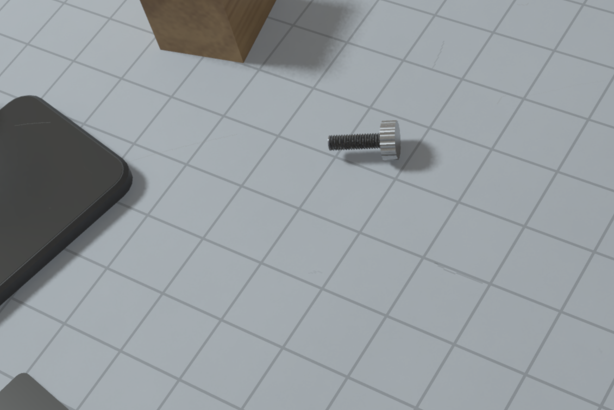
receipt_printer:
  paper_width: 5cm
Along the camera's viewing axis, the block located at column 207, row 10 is 50cm out.
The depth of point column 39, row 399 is 44cm.
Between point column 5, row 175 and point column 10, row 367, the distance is 8cm.
